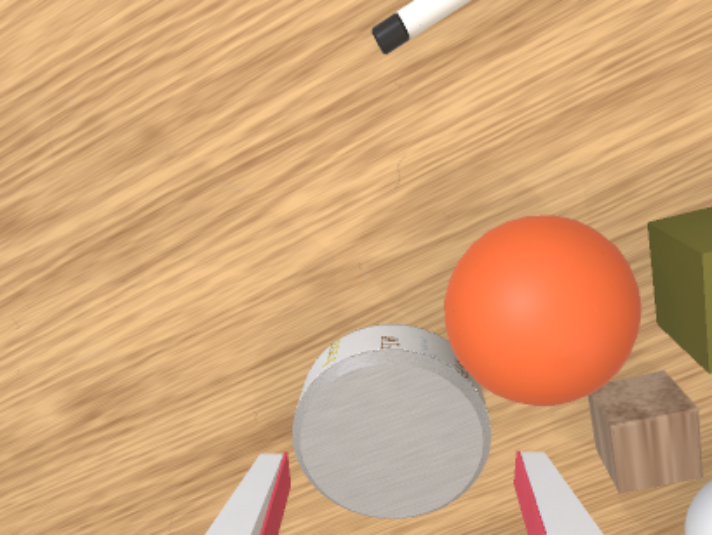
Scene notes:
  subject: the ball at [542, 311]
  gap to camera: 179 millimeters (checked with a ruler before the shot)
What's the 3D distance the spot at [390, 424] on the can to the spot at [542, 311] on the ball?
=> 87 millimeters
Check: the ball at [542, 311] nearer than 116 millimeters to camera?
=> no
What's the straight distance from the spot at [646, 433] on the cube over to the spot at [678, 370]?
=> 46 millimeters
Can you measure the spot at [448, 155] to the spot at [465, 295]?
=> 65 millimeters
